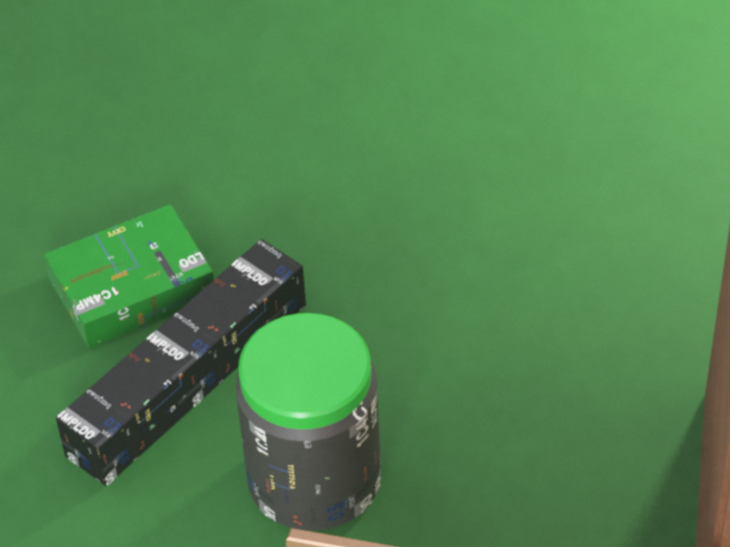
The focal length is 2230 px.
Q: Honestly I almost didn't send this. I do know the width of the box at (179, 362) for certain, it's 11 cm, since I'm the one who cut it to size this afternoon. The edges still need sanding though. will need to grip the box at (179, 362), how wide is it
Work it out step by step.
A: Physical size = 11.0 cm (from the question)
Answer: 11.0 cm
